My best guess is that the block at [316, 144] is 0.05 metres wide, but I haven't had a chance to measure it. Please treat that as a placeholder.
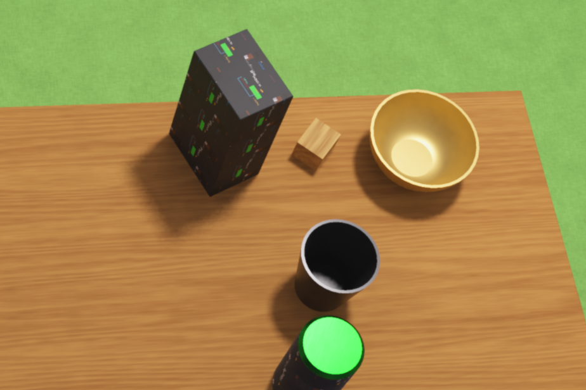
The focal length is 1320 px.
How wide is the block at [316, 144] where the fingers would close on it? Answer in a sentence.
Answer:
The physical width of the block at [316, 144] comes out to 0.04 metres.
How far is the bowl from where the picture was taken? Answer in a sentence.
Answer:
The range from the camera to the bowl is 1.53 metres.
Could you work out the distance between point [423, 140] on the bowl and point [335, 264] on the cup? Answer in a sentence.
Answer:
Taking depth into account, point [423, 140] on the bowl and point [335, 264] on the cup are 0.2 metres apart.
